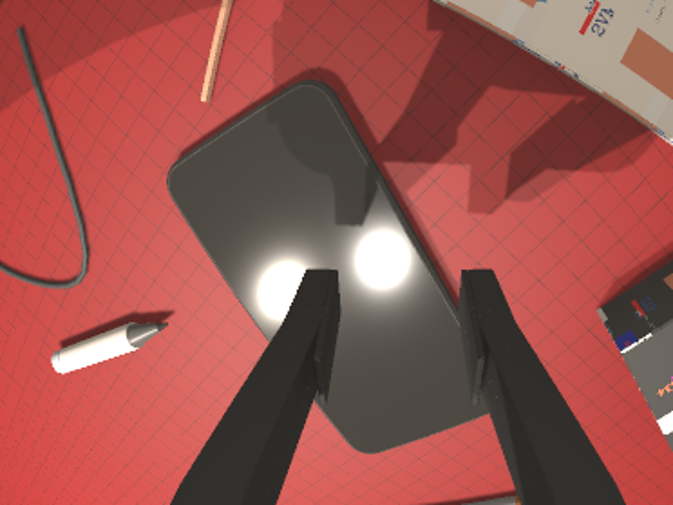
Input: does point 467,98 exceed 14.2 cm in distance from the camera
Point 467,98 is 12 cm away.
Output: no
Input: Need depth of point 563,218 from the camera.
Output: roughly 12.8 cm
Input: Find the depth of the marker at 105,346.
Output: roughly 16.4 cm
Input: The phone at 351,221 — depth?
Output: roughly 13.2 cm
